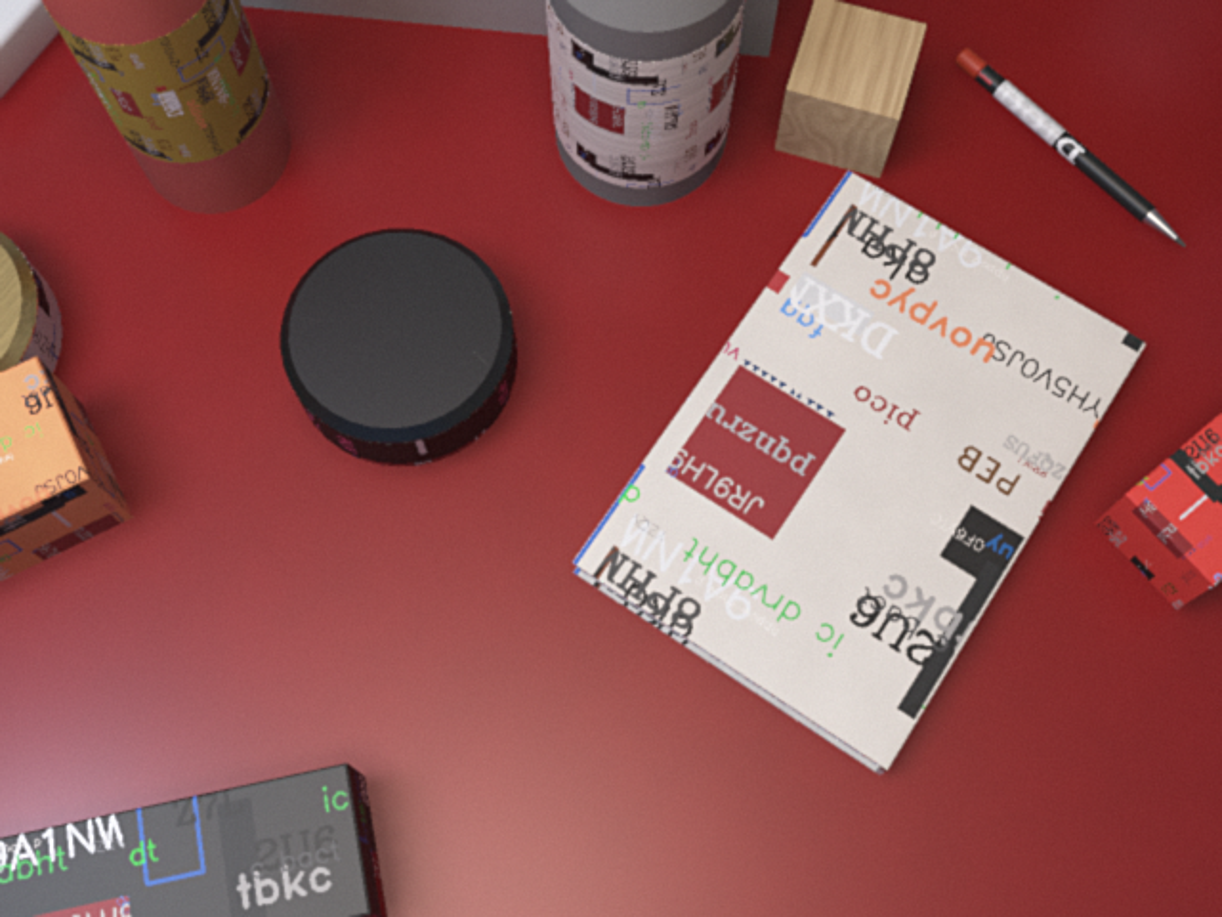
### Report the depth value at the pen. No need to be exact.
Roughly 59 cm.

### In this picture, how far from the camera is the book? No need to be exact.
Roughly 54 cm.

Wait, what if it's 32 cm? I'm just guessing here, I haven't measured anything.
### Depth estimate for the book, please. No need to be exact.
Roughly 54 cm.

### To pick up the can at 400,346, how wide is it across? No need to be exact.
Roughly 8 cm.

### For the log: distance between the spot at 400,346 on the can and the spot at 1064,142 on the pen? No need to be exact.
Roughly 28 cm.

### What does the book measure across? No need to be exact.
Roughly 13 cm.

